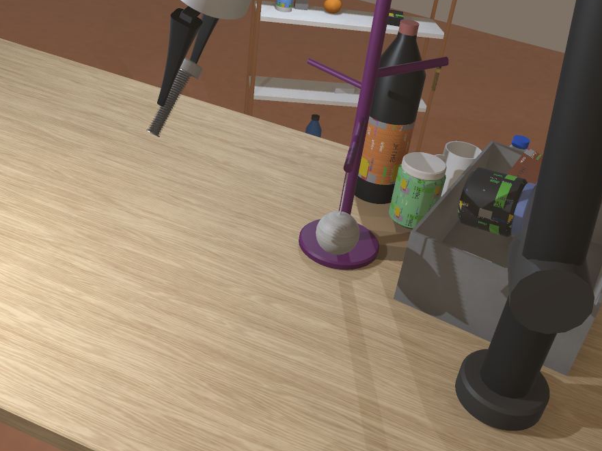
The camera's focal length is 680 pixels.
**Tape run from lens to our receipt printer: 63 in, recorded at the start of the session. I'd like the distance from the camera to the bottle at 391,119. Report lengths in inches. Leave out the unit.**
43.9

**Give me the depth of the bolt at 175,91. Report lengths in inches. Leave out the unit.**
28.3

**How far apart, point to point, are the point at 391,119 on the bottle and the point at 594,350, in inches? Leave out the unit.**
18.8

